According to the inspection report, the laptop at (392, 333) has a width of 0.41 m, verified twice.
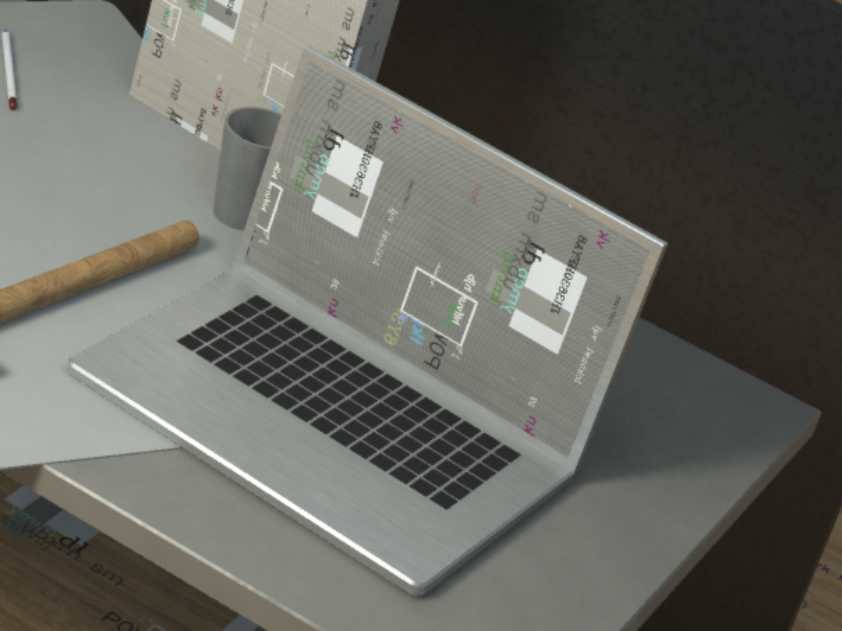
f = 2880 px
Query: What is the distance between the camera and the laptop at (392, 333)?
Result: ~2.8 m
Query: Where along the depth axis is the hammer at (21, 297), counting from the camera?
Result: ~2.73 m
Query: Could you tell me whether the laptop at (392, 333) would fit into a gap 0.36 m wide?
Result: no
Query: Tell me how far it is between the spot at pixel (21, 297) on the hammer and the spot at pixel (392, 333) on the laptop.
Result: ~0.36 m
